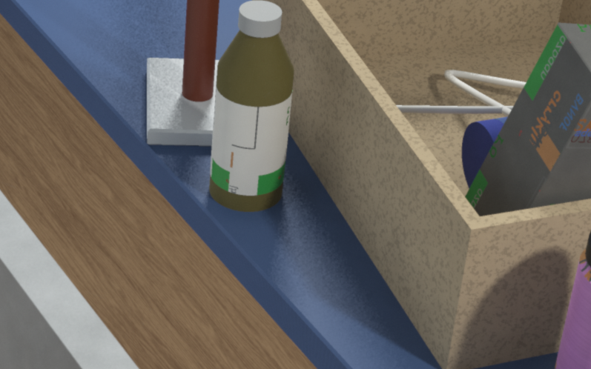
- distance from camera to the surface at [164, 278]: 266.8 centimeters.
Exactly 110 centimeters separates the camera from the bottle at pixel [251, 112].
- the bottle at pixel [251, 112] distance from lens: 110 centimeters.
